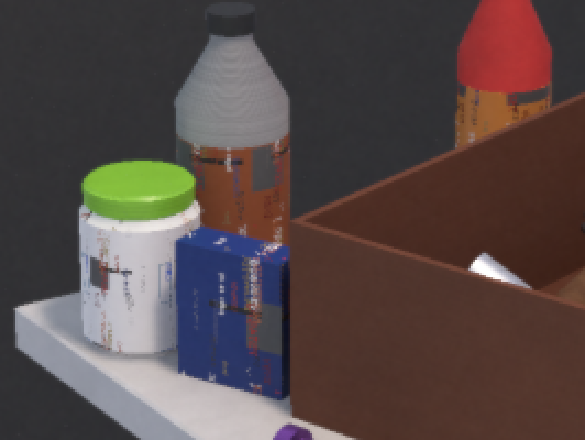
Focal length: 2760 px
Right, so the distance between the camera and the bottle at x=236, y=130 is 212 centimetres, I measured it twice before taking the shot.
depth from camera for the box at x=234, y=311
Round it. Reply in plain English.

The box at x=234, y=311 sits 204 centimetres from the camera.

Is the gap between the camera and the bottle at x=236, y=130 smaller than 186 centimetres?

No

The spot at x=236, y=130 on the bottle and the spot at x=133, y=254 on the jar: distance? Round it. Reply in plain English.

The 3D distance between the spot at x=236, y=130 on the bottle and the spot at x=133, y=254 on the jar comes to 13 centimetres.

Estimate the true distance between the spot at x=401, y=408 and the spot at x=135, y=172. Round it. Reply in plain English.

A straight line from the spot at x=401, y=408 to the spot at x=135, y=172 would be 31 centimetres long.

